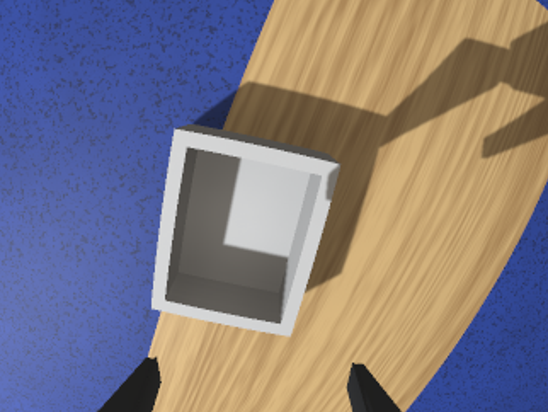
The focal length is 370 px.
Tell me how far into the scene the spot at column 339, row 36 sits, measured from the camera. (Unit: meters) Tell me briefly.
Depth: 0.187 metres.
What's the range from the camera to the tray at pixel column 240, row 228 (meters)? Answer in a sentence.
It's roughly 0.212 metres from the lens.
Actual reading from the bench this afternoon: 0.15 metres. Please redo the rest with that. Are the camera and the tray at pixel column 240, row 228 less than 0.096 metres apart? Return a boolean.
False
